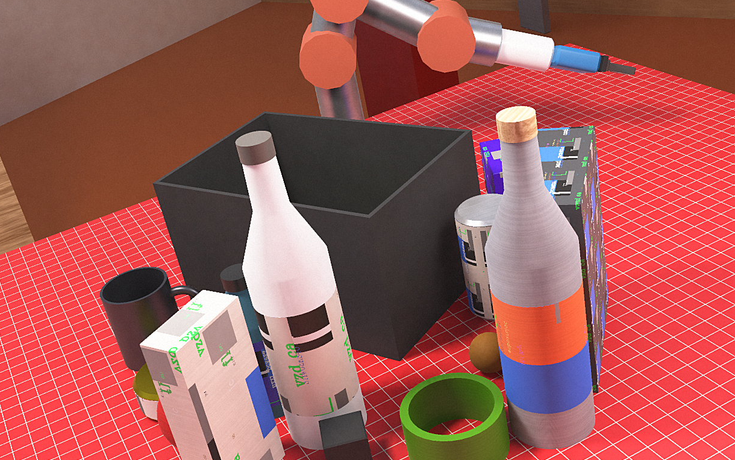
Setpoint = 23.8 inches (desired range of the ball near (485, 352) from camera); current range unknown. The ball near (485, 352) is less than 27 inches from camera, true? No
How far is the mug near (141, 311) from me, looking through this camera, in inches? The camera depth at the mug near (141, 311) is 40.3 inches.
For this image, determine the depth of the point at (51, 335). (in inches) The depth of the point at (51, 335) is 45.9 inches.
